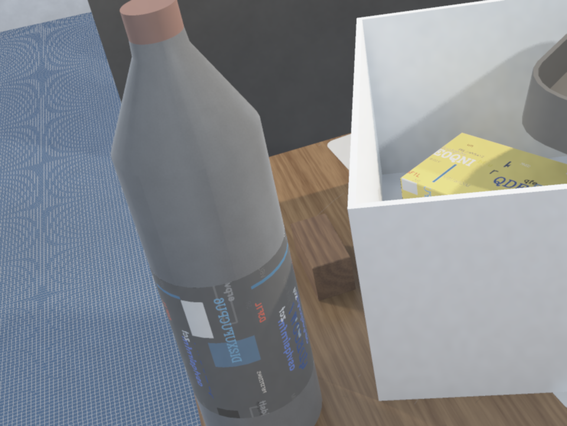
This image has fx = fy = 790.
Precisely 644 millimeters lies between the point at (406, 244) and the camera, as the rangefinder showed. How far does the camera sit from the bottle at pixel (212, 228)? The camera sees the bottle at pixel (212, 228) at a depth of 583 millimeters.
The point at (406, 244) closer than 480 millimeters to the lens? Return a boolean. False
